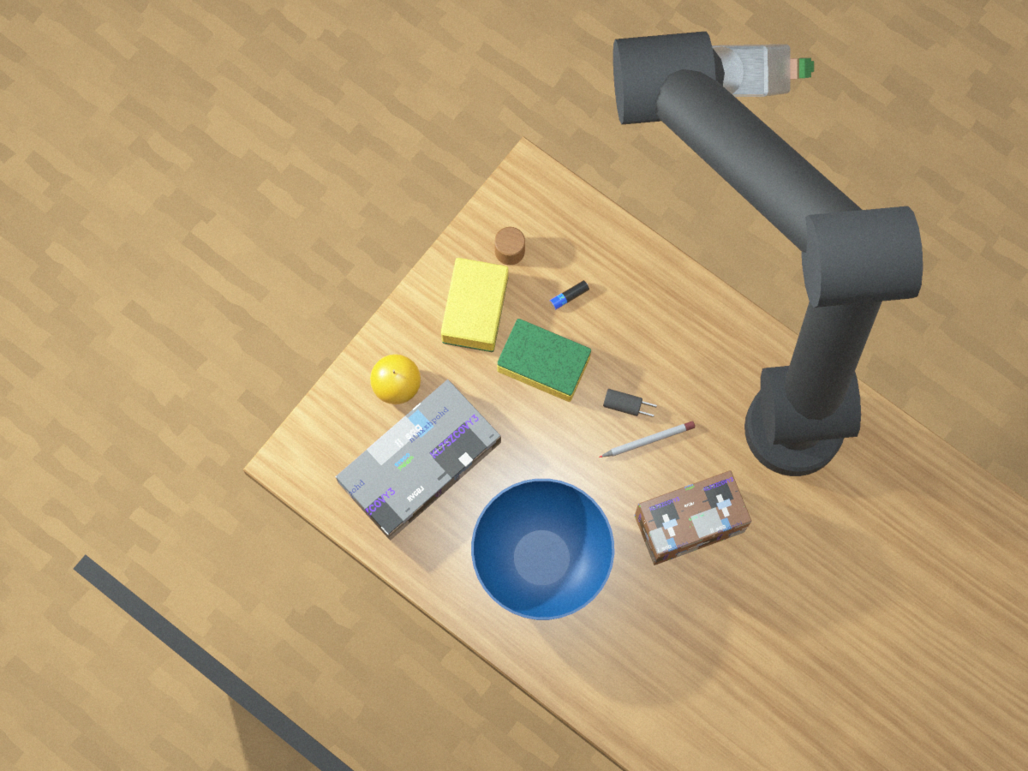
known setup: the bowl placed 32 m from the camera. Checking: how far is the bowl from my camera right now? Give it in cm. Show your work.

32 m can't be right, so I'll go by the picture.
Actual size ≈ 16.7 cm
Edge pixels: (471, 549), (613, 549)
Size in the image = 613 − 471 = 142 px
Focal length ≈ 1810 px
Depth = focal length × actual size / size in the image = 1810 × 16.7 / 142 = 212.9 cm
